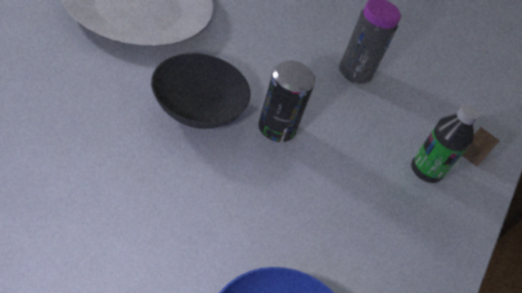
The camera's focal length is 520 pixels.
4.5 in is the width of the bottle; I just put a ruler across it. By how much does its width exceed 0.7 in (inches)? 3.8 in
